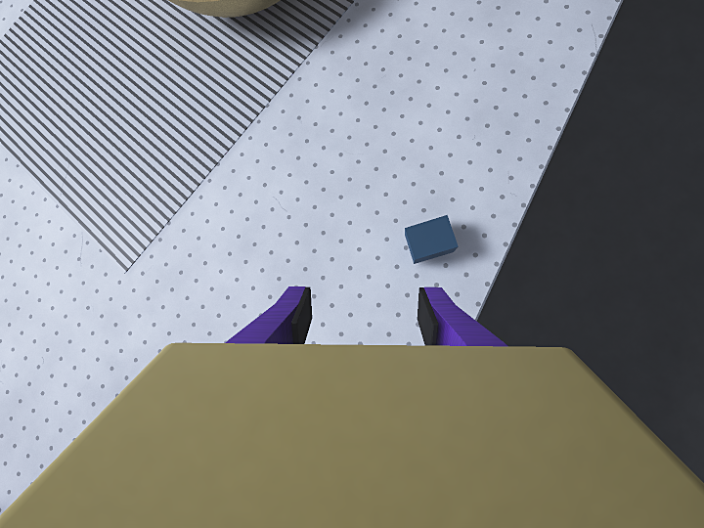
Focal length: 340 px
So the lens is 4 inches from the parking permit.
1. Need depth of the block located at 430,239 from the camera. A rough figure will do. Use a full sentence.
The distance from the camera to the block located at 430,239 is 10 inches.
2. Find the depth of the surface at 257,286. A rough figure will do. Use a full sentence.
The surface at 257,286 has a depth from the camera of 12 inches.
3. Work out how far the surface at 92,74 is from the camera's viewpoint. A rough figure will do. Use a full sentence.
The surface at 92,74 sits 14 inches from the camera.
